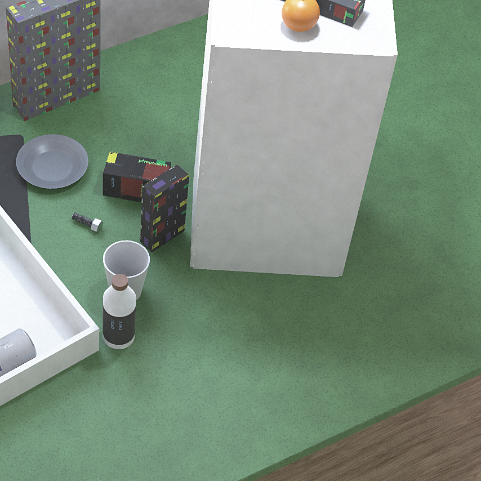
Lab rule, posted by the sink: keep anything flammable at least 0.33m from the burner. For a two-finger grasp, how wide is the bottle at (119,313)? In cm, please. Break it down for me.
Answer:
Depth: about 243.5 cm
Opposite edges: (103, 311), (135, 311)
Size in pixels = 135 - 103 = 32 px
Focal length: about 1300 px
Actual size = depth * size in pixels / focal length = 243.5 * 32 / 1300 = 6.0 cm
